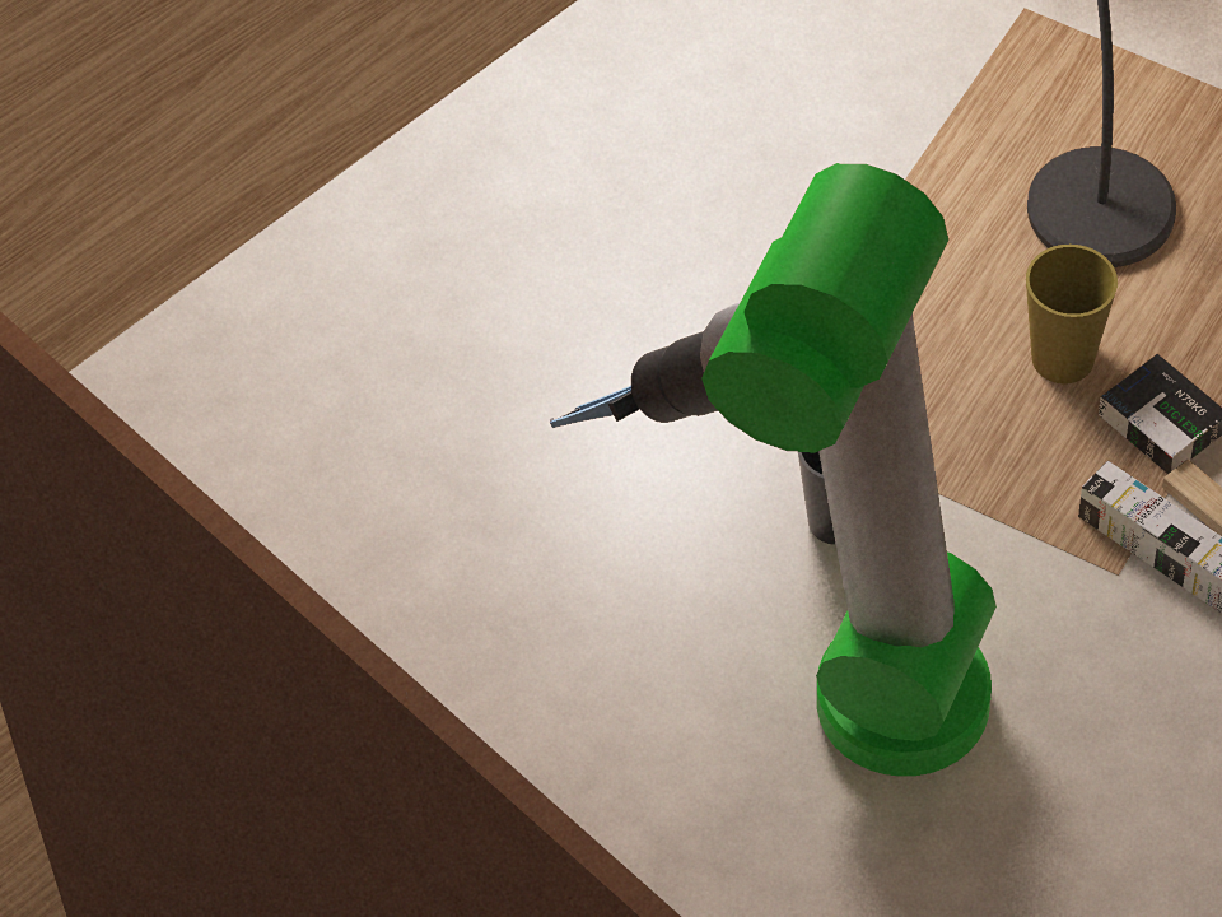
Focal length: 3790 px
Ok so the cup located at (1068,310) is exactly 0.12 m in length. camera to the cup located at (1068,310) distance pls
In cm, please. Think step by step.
Physical size ~ 12.0 cm (your figure)
Endpoints: (1071, 245), (1071, 382)
Size in pixels = 382 - 245 = 137 px
Depth = focal length * physical size / size in pixels = 3790 * 12.0 / 137 = 332.0 cm
